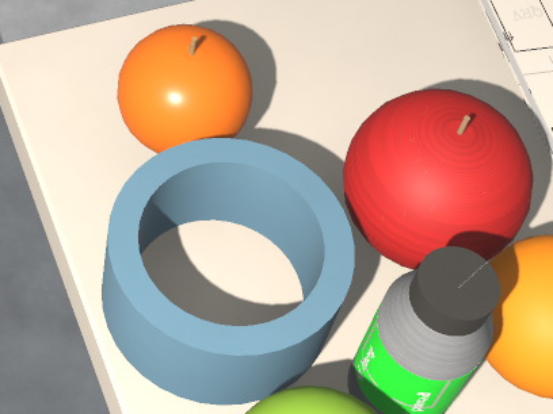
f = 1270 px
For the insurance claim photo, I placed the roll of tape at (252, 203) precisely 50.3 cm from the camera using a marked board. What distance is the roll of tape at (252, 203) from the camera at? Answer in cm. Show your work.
Depth ~ 50.3 cm (given)
No estimate is needed, so the answer is 50.3 cm.
